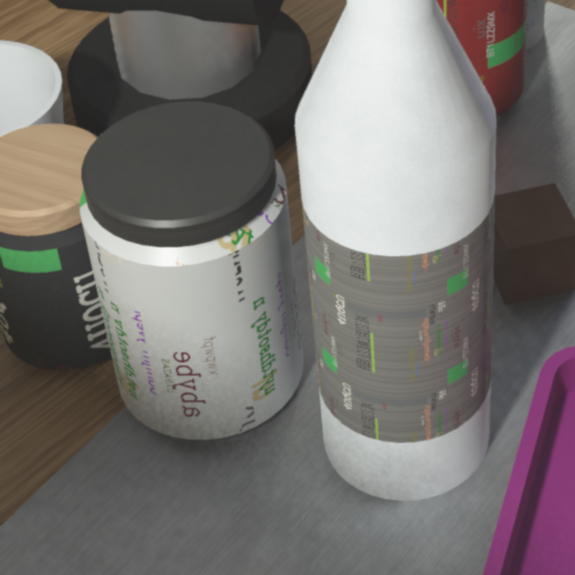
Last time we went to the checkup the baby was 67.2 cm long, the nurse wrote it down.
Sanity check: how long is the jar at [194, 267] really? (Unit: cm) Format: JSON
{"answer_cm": 15.3}
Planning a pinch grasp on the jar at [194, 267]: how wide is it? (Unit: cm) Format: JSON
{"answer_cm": 8.4}
